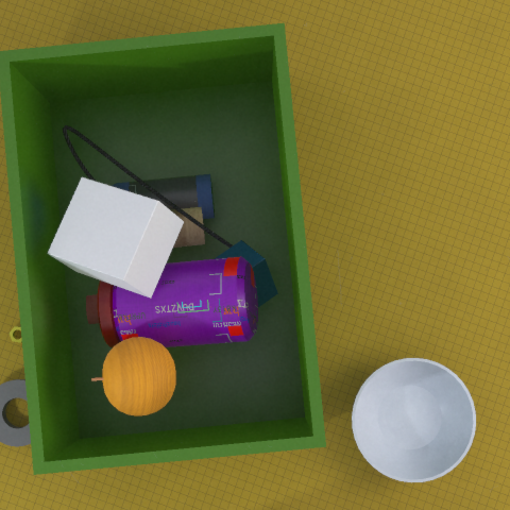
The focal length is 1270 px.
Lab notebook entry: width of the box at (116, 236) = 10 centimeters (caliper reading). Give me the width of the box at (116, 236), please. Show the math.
Physical size ≈ 10.0 cm, as given
No estimate is needed, so the answer is 10.0 cm.
